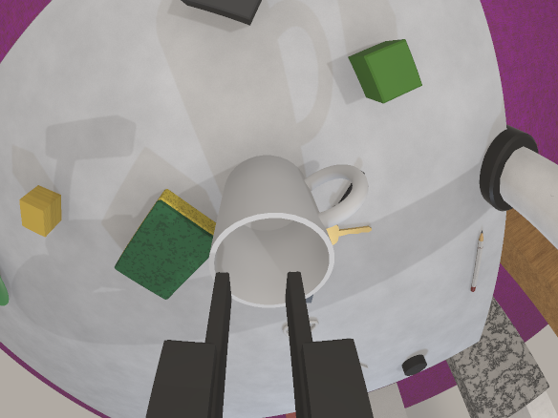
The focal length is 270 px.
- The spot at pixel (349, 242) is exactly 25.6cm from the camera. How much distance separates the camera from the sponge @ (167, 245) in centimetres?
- Roughly 21cm
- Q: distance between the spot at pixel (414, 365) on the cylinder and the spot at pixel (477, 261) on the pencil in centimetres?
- Roughly 22.7cm
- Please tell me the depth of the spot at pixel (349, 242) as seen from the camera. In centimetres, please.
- 25.6cm
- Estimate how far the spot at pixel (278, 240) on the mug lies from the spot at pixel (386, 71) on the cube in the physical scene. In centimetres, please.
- Roughly 15.1cm
